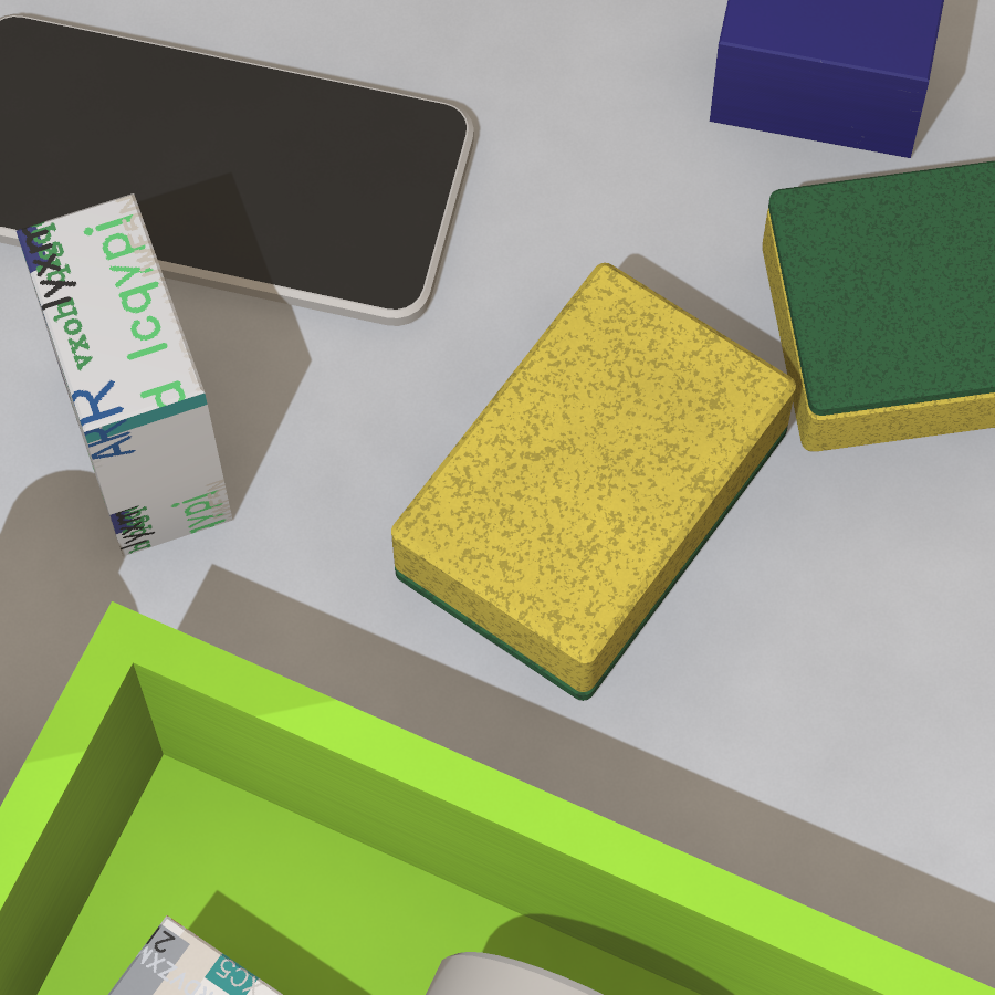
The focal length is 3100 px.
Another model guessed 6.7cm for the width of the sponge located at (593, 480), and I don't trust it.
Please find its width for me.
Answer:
Around 6.9cm.
